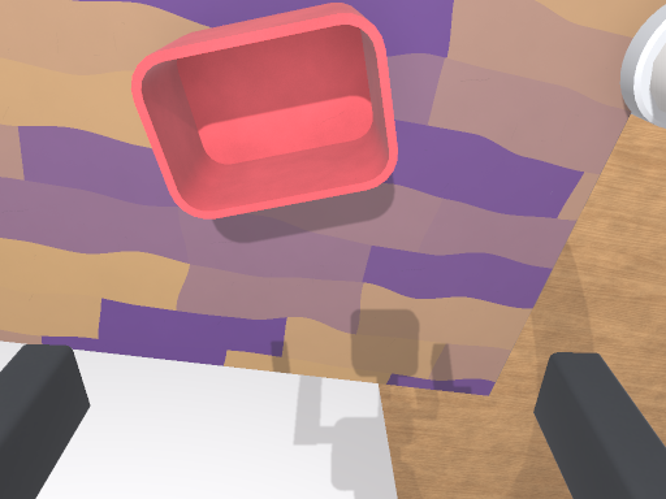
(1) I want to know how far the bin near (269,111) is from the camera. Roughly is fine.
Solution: 0.35 metres from the camera.
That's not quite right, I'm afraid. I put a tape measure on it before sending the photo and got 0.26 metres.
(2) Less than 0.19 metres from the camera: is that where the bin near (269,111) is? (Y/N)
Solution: N
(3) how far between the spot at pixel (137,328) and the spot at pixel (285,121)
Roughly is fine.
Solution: It comes to 0.18 metres.
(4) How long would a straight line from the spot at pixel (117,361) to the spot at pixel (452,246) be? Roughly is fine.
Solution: Straight line: 0.55 metres.
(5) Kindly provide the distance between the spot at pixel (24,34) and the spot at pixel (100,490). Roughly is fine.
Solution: 0.47 metres
